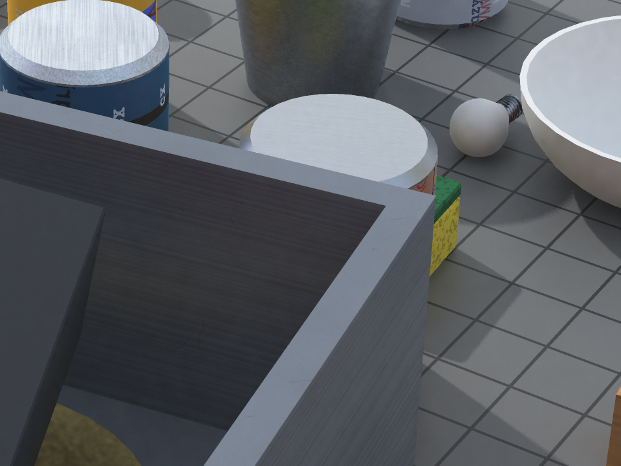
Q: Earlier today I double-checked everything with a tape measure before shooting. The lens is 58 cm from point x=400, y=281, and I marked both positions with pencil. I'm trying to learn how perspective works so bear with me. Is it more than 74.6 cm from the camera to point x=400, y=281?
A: no
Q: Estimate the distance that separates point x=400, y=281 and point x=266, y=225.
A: 4.5 cm
